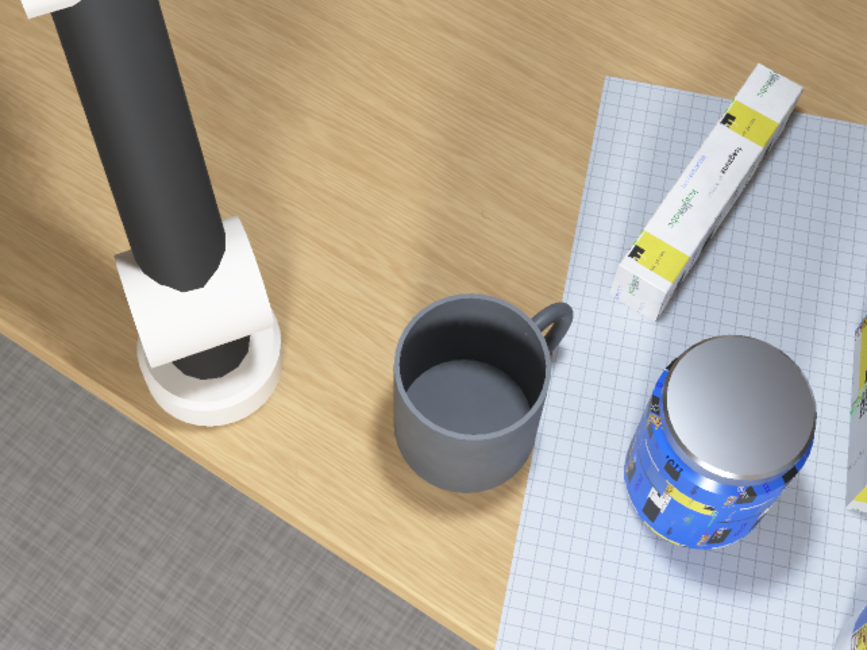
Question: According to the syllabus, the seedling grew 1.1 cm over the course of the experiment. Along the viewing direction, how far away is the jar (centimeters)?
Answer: Approximately 77.3 cm.

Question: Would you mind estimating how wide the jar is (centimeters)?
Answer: Approximately 8.5 cm.

